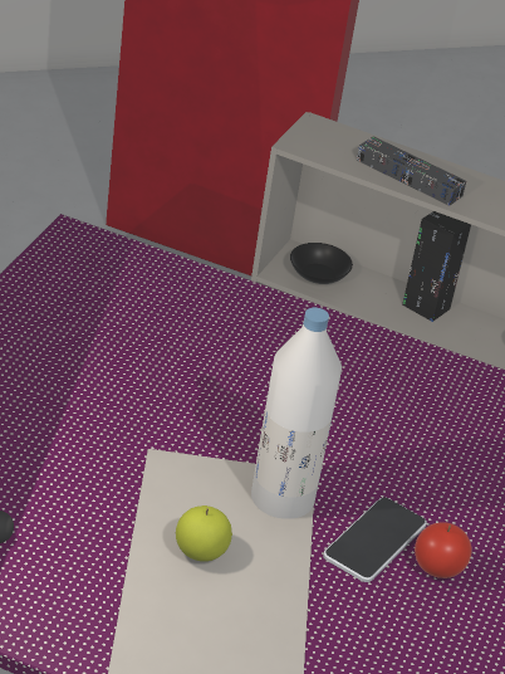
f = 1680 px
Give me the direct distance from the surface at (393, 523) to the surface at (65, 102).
Roughly 9 feet
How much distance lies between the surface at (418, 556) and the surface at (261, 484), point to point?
Roughly 0.8 feet
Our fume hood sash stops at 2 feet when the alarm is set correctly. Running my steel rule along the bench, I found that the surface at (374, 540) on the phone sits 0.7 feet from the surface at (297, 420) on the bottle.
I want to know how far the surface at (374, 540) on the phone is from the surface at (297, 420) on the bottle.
0.7 feet
